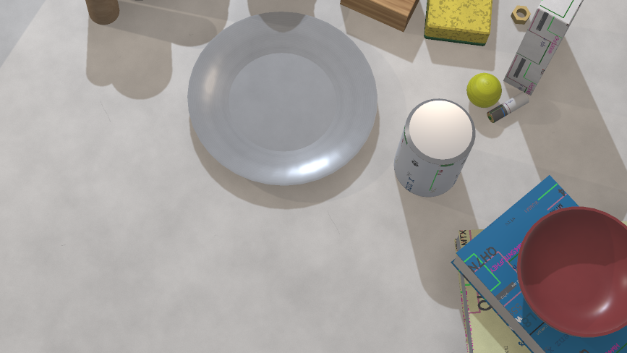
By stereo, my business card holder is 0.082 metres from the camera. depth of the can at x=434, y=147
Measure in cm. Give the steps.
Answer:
Real size ≈ 7.1 cm
Edges: (402, 133), (464, 162)
Size in pixels = sqrt((464 - 402)^2 + (162 - 133)^2) = 68 px
Focal length ≈ 1210 px
Depth = focal length * real size / size in pixels = 1210 * 7.1 / 68 = 126.3 cm
